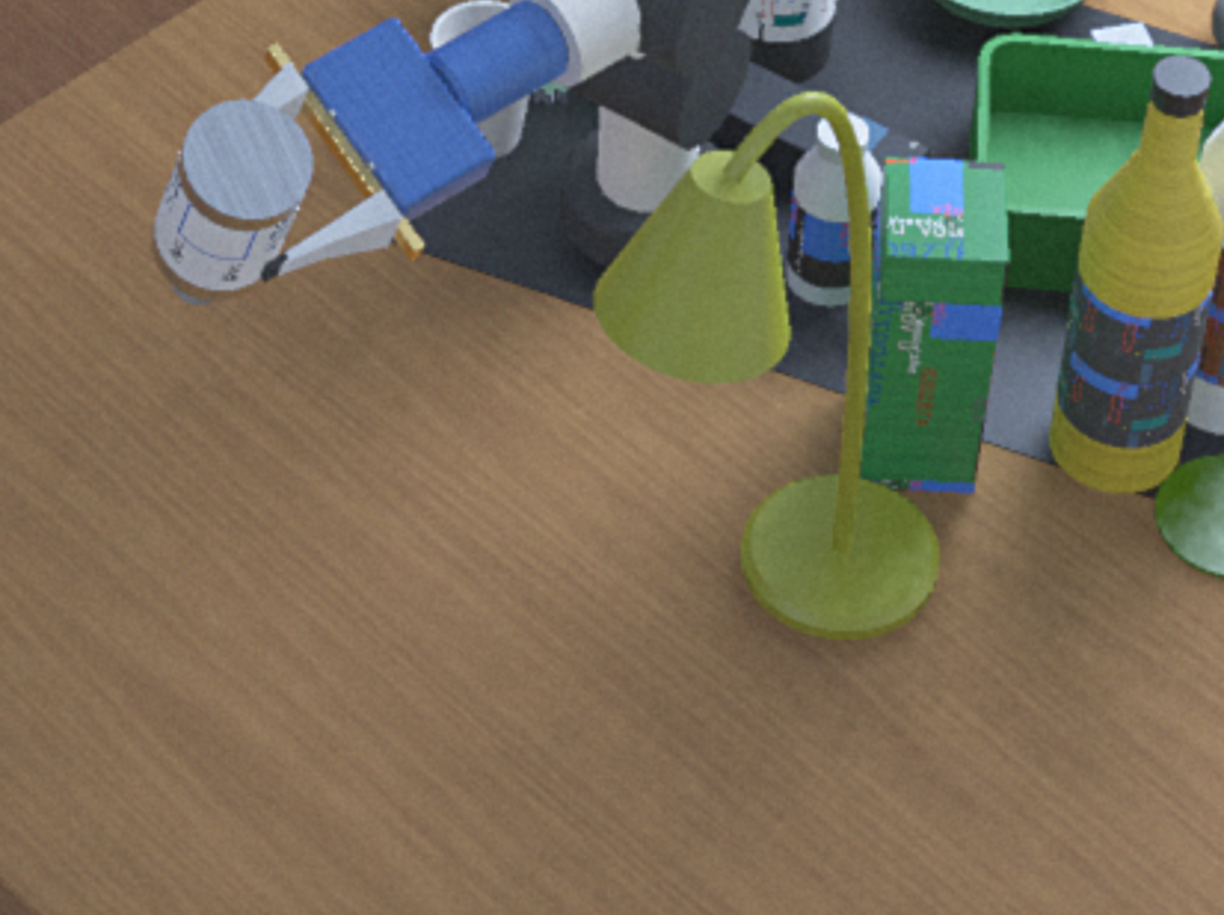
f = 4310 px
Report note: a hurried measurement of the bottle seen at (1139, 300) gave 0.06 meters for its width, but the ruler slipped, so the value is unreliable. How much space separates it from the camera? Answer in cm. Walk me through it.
Physical size ≈ 7.4 cm
Edge pixels: (1080, 262), (1214, 286)
Size in pixels = √((1214 - 1080)² + (286 - 262)²) = 136 px
Distance from the camera = focal length · physical size / size in pixels = 4310 · 7.4 / 136 = 234.5 cm
